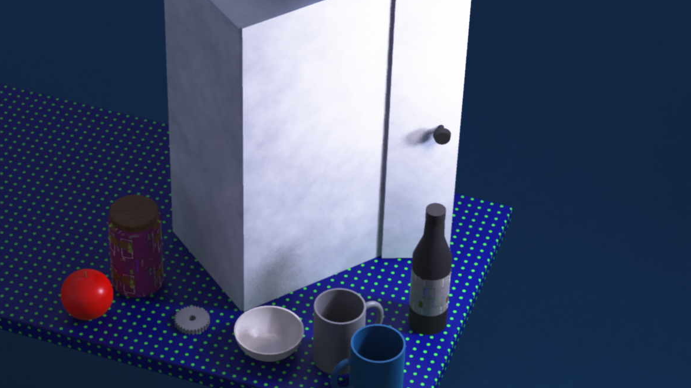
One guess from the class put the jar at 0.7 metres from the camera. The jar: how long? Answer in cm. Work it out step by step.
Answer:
Distance ≈ 311.2 cm
Edge pixels: (133, 195), (137, 296)
Apparent span = √((137 - 133)² + (296 - 195)²) = 101 px
Focal length ≈ 2000 px
True span = distance × apparent span / focal length = 311.2 × 101 / 2000 = 15.7 cm
